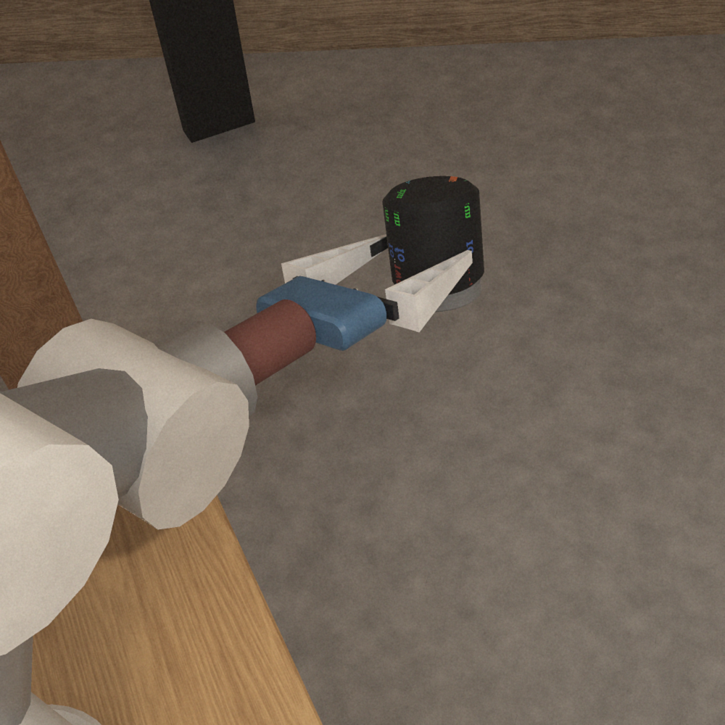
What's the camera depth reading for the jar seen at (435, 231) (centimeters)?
65.7 centimetres
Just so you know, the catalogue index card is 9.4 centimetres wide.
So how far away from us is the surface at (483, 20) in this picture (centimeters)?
273.6 centimetres
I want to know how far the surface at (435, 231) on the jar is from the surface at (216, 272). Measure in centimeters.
151.7 centimetres
